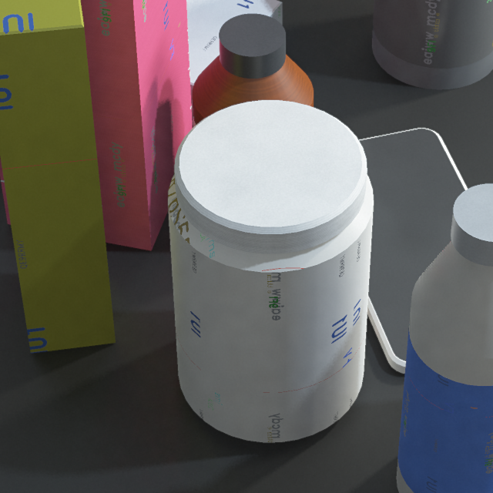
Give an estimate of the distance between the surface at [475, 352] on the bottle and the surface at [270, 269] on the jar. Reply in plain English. roughly 0.089 m
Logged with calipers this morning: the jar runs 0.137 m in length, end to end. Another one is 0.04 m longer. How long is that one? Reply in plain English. It works out to 0.177 m.
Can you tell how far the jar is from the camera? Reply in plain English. 0.635 m.
